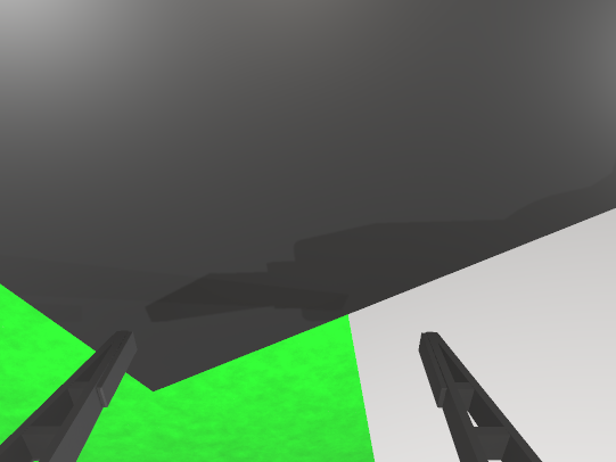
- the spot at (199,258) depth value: 14.7 centimeters
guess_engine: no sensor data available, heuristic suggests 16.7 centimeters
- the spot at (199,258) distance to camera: 14.7 centimeters
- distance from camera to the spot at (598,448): 38.6 centimeters
